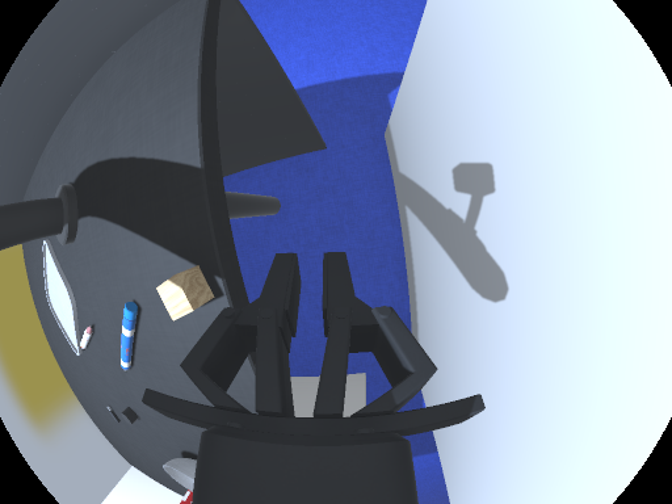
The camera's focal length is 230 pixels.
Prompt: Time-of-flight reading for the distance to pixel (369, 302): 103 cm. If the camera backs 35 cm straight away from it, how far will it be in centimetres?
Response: 138

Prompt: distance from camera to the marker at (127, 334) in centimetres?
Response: 16

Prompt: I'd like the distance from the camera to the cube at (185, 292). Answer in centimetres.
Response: 12.6

